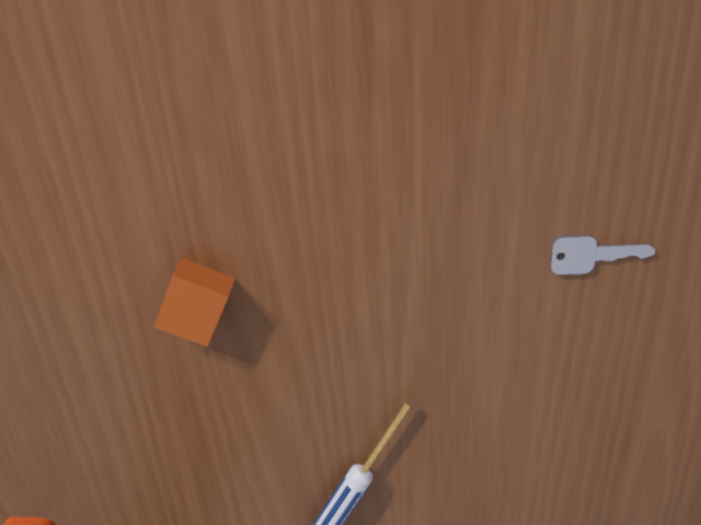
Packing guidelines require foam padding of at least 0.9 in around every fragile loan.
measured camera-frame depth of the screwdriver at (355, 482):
14.3 in
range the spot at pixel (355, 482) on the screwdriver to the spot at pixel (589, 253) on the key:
6.7 in
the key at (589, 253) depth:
11.8 in
